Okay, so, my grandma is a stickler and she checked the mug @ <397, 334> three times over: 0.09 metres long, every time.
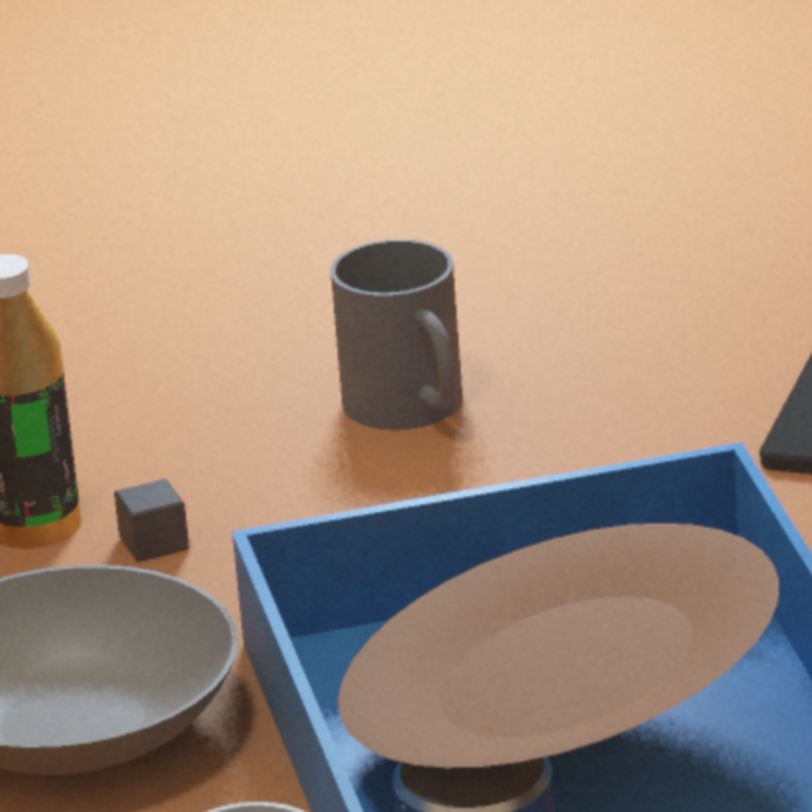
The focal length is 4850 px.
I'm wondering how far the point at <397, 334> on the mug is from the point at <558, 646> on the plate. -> I get 0.27 metres.
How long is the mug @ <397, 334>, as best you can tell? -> 0.09 metres, going by the figure you gave.
